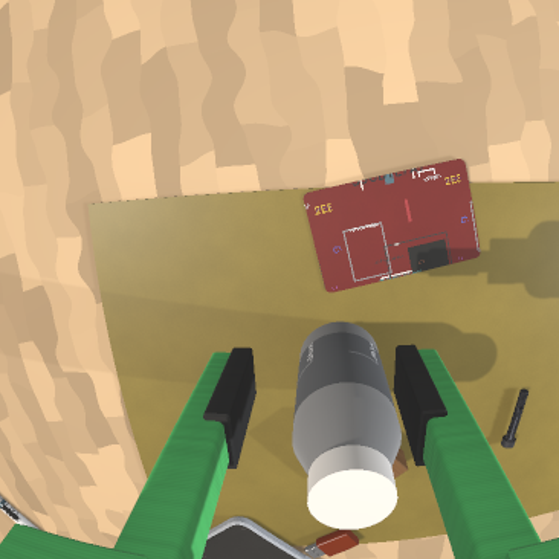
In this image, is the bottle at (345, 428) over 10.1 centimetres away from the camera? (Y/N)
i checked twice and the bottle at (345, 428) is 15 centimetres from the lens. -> Y
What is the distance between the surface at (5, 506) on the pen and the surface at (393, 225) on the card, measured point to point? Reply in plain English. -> The 3D distance between the surface at (5, 506) on the pen and the surface at (393, 225) on the card comes to 41.7 centimetres.
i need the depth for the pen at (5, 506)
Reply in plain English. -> Relative to the camera, the pen at (5, 506) sits at a depth of 31.6 centimetres.
